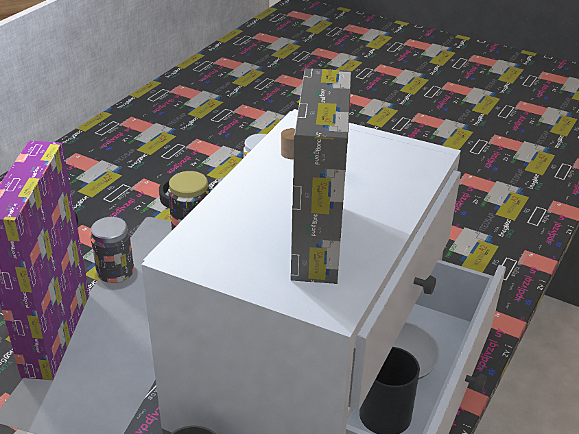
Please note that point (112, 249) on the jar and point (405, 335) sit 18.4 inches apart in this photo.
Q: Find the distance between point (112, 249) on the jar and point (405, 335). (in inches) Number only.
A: 18.4
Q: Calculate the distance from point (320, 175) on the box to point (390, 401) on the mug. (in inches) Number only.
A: 14
